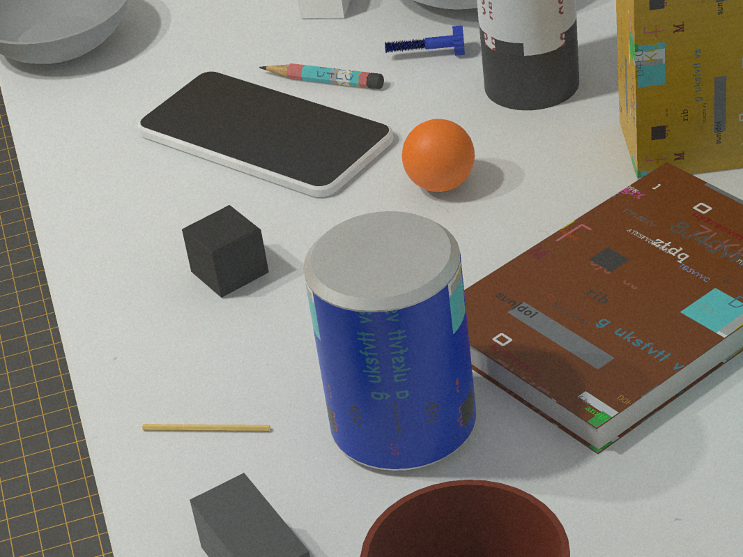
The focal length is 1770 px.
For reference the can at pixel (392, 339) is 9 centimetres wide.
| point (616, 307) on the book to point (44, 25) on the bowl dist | 66 centimetres |
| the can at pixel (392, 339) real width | 9 centimetres |
